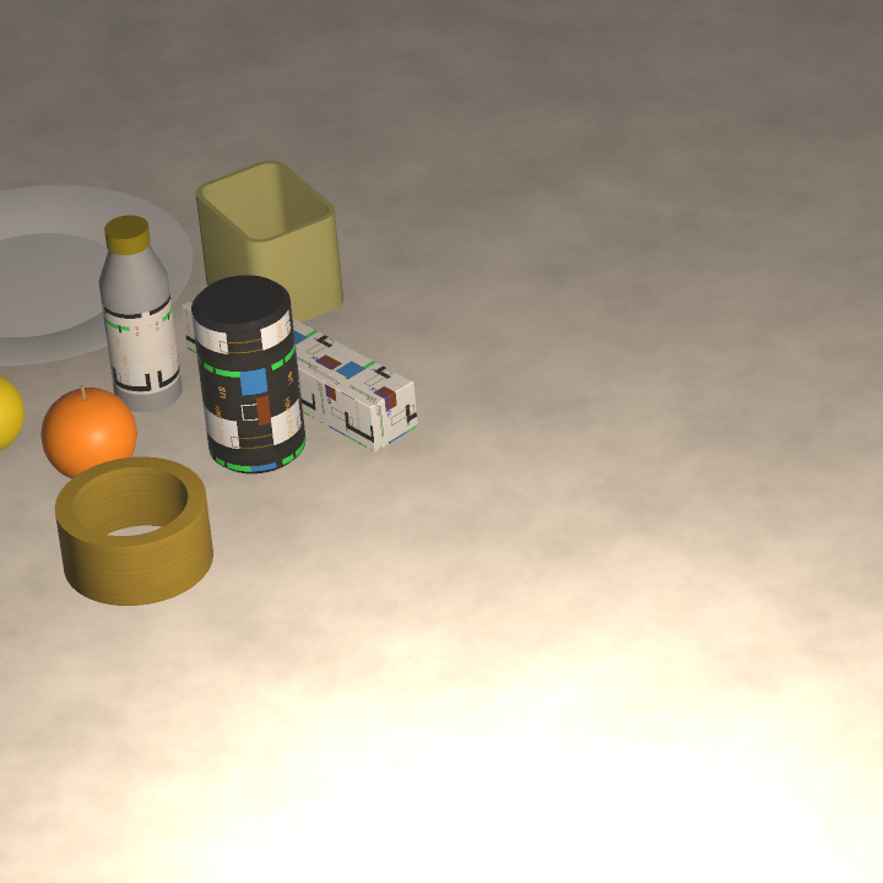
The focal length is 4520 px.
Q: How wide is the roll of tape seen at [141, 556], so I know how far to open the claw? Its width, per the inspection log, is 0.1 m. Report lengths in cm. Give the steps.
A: Real span ~ 10.0 cm (as stated)
Answer: 10.0 cm
